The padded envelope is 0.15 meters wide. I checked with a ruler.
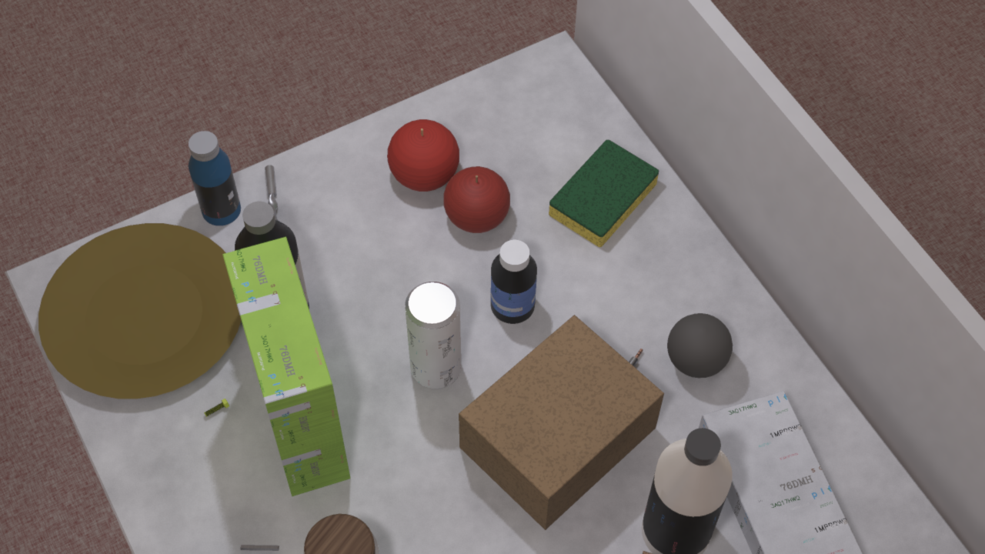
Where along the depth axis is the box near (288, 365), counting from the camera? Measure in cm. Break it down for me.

Actual size ≈ 6.0 cm
Opposite edges: (257, 375), (323, 356)
Apparent size = √((323 − 257)² + (375 − 356)²) = 69 px
Focal length ≈ 1420 px
Depth = focal length × actual size ÷ apparent size = 1420 × 6.0 ÷ 69 = 123.5 cm
